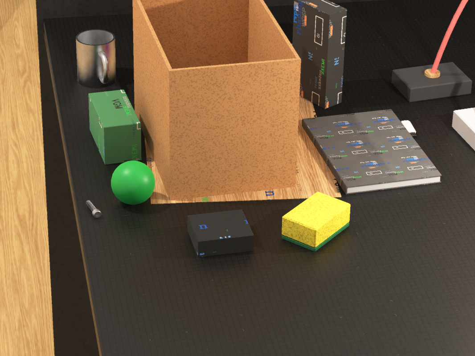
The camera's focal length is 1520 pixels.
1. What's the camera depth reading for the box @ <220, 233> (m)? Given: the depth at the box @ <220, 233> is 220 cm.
2.2 m
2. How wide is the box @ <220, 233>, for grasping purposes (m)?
0.09 m
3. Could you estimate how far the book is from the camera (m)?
2.46 m
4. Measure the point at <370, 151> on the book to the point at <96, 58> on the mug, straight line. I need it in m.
0.52 m
